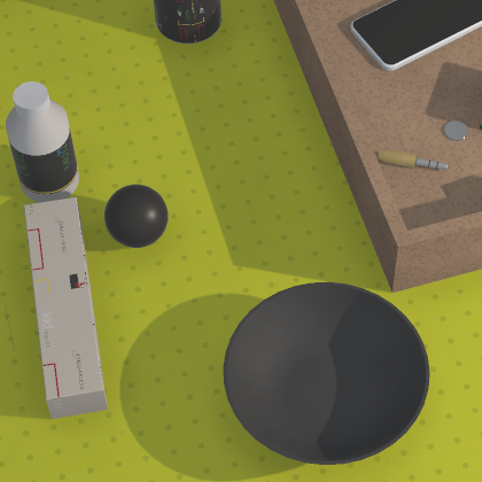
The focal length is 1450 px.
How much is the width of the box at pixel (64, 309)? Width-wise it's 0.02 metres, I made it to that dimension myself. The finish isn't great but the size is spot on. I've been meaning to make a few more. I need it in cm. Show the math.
Actual size: about 2.0 cm, as given
So the width is 2.0 cm.
